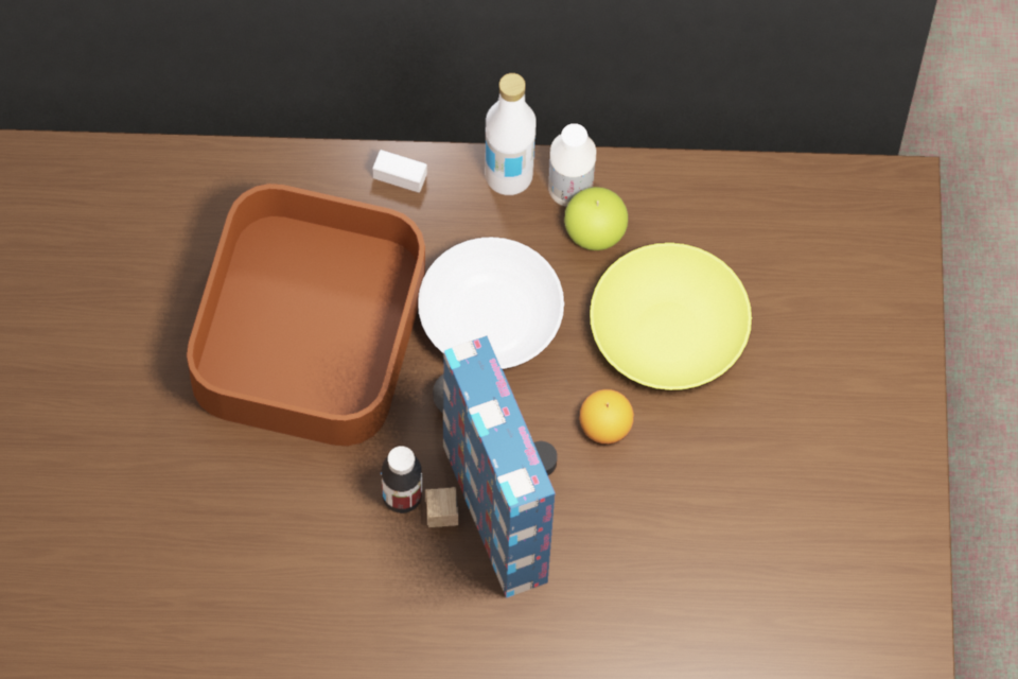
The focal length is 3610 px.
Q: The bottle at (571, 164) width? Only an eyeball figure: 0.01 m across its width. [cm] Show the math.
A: Distance from the camera: about 440.7 cm
Opposite edges: (549, 163), (594, 167)
Span in the image = sqrt((594 - 549)^2 + (167 - 163)^2) = 45 px
Physical span = distance from the camera * span in the image / focal length = 440.7 * 45 / 3610 = 5.5 cm
